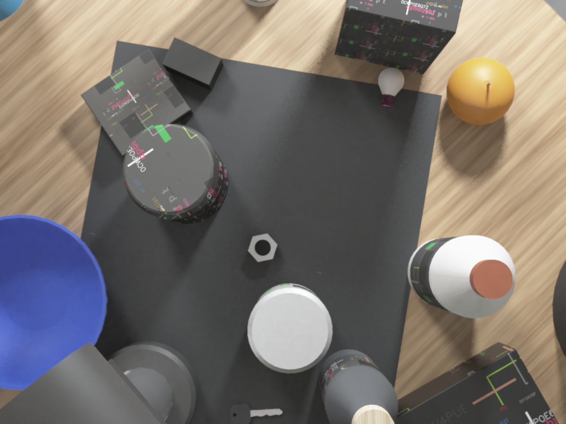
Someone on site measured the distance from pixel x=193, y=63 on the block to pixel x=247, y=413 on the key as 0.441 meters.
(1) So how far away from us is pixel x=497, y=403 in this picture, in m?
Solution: 0.943
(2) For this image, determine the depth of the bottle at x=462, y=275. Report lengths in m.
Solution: 0.812
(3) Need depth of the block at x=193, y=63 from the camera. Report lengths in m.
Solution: 1.003
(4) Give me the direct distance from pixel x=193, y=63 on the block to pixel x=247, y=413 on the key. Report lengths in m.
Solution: 0.441
